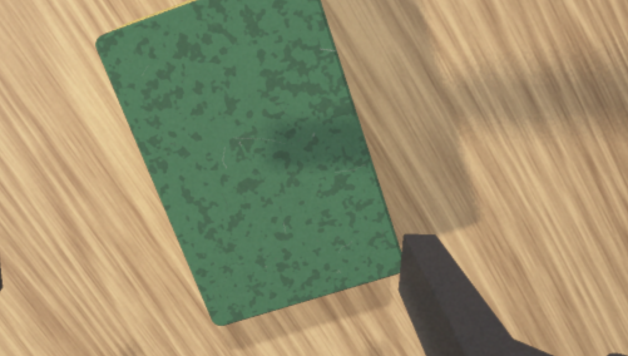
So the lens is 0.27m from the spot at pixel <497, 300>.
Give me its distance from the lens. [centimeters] 27 cm
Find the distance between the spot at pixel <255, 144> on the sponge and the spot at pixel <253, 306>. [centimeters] About 5.8 cm
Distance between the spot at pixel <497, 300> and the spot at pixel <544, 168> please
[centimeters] About 5.8 cm
